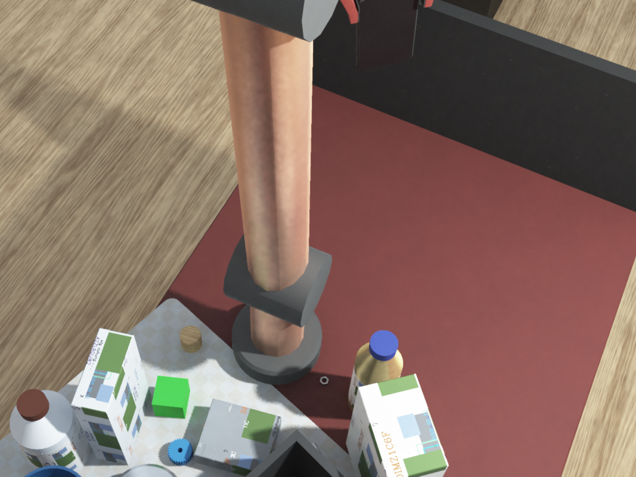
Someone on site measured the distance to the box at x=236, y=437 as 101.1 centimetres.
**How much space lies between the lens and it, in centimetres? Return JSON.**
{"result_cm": 101.1}

